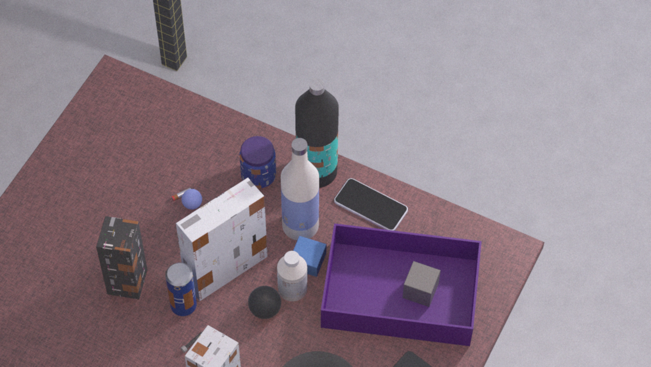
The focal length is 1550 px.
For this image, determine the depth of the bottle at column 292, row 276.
3.06 meters
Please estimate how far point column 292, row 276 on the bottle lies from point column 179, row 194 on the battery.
0.35 meters
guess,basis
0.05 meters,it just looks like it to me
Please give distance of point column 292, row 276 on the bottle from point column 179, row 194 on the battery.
0.35 meters
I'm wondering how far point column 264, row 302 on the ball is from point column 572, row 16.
2.03 meters
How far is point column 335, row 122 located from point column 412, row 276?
0.34 meters
